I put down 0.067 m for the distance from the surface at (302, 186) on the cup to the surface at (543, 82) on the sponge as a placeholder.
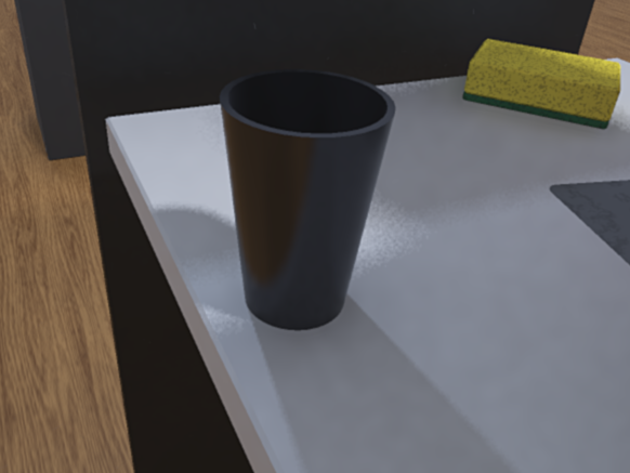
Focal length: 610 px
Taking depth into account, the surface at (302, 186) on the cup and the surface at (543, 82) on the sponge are 0.33 m apart.
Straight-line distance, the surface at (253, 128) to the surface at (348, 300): 0.108 m.
